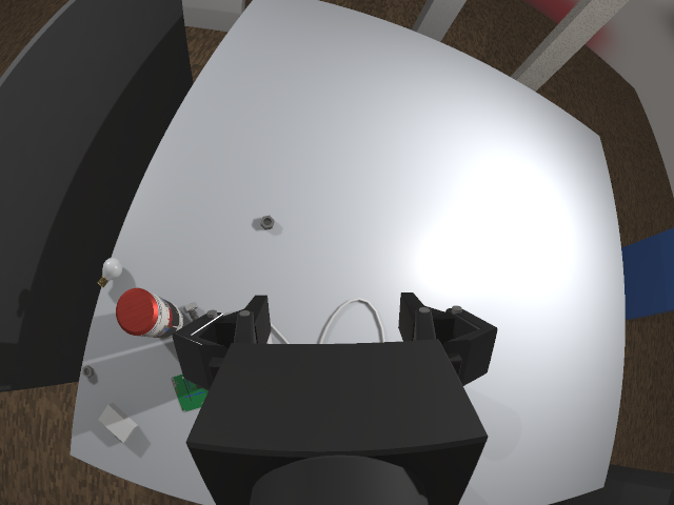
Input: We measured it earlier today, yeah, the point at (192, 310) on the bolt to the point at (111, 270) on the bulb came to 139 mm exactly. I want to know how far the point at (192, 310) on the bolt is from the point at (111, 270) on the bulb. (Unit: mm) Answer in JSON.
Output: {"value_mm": 139}
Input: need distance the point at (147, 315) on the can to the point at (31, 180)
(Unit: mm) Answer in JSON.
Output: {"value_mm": 459}
